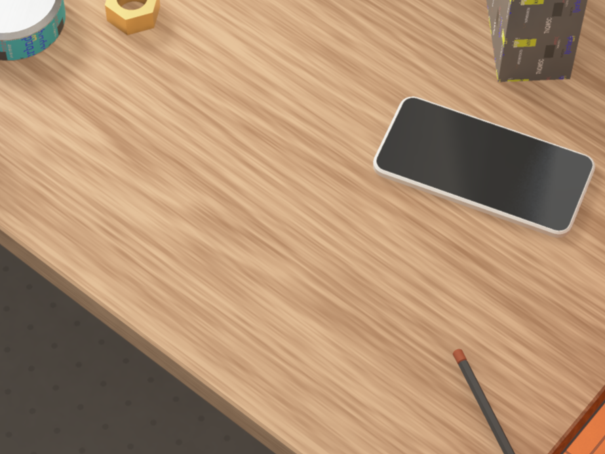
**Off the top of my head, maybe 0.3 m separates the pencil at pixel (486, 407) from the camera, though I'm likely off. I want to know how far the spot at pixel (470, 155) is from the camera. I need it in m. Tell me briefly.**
I'd estimate 1.43 m.

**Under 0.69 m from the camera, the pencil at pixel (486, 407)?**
no

